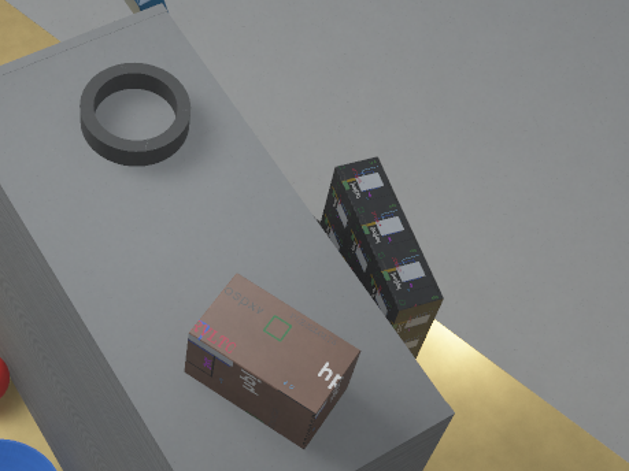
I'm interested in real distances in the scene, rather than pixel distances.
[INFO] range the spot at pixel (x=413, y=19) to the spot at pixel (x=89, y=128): 193 centimeters
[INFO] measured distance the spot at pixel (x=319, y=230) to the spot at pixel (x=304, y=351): 17.6 centimeters
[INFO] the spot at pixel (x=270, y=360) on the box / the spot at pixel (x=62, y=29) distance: 198.8 centimeters
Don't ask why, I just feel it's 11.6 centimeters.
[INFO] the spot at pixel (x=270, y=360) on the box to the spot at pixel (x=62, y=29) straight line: 198.8 centimeters
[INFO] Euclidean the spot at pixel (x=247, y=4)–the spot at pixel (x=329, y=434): 201.9 centimeters
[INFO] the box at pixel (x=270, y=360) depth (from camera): 103.2 centimeters
